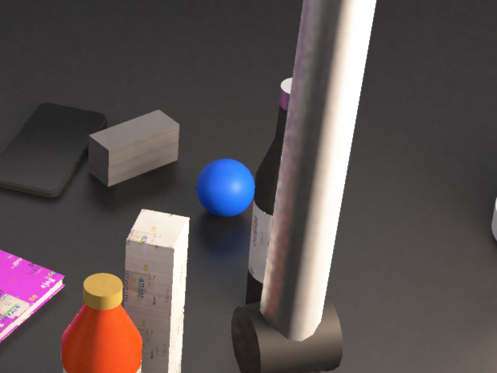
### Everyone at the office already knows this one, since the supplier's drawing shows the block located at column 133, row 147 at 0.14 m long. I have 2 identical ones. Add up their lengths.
0.28 m

